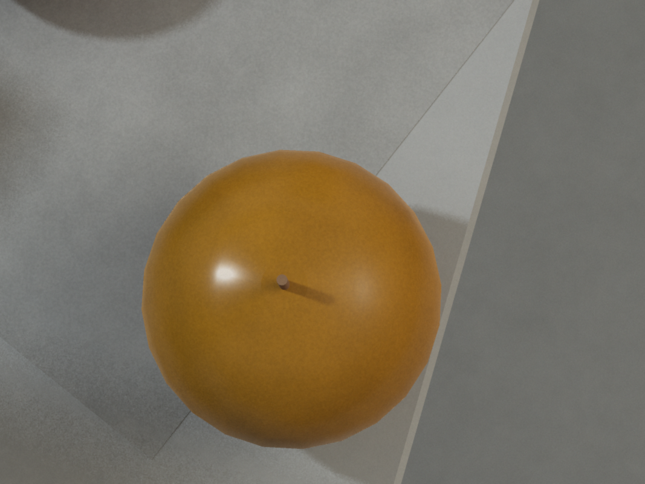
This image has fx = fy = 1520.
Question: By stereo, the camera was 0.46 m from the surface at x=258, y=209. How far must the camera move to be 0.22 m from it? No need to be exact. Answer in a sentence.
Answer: It works out to 0.24 m.

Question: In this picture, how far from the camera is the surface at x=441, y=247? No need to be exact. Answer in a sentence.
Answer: The camera is separated from the surface at x=441, y=247 by 0.54 m.

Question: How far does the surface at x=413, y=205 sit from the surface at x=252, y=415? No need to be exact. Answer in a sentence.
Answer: From the surface at x=252, y=415 to the surface at x=413, y=205 it is 0.12 m.

